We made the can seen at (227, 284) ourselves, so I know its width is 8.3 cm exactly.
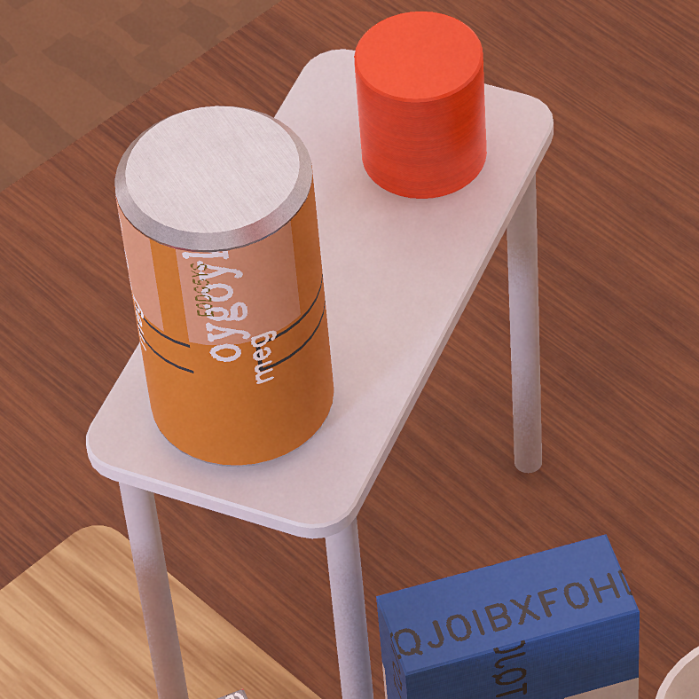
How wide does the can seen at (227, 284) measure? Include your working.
Real size = 8.3 cm (as stated)
No estimate is needed, so the answer is 8.3 cm.
